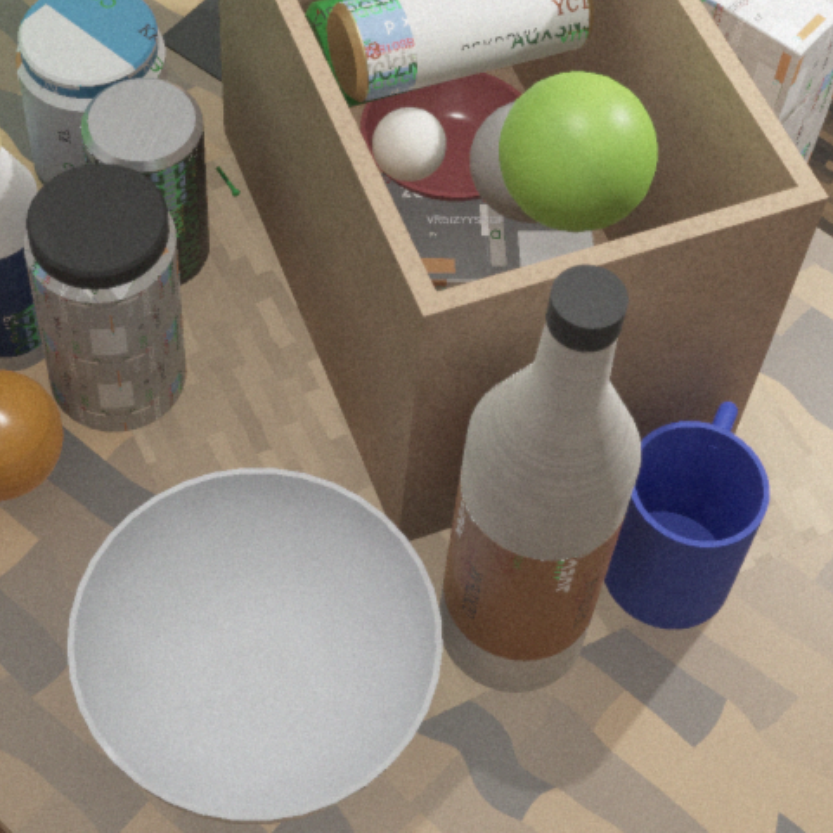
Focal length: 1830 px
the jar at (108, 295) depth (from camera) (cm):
90.3
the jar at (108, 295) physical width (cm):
7.2
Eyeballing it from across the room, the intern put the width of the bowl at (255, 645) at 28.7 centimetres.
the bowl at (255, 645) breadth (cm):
17.6
